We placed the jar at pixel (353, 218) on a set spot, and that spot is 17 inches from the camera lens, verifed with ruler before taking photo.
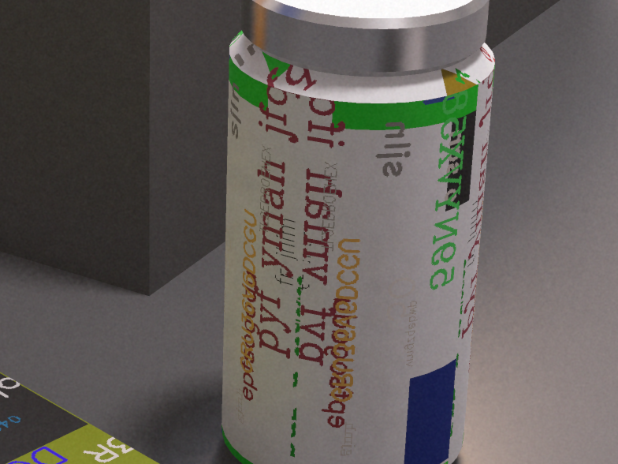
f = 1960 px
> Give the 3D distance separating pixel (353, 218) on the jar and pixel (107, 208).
Around 5.6 inches.
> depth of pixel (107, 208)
Around 21.9 inches.
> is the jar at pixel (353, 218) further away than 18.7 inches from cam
Nope.
